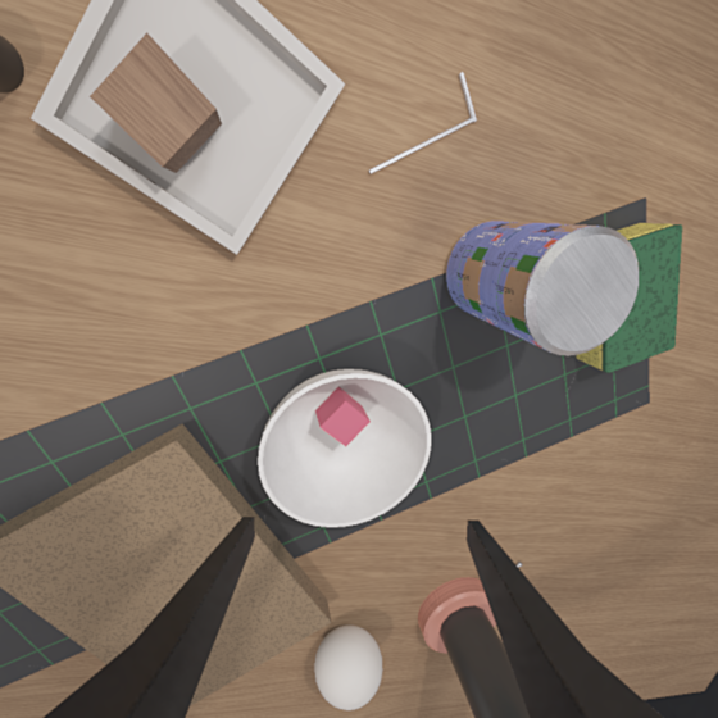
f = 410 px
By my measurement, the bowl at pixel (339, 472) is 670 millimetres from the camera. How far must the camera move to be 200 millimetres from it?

470 millimetres

